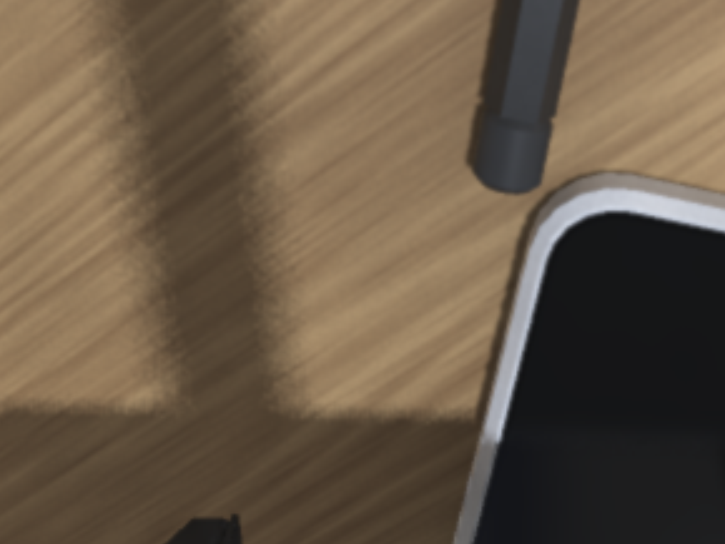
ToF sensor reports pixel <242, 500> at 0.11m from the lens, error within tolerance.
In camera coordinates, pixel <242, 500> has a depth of 0.11m.
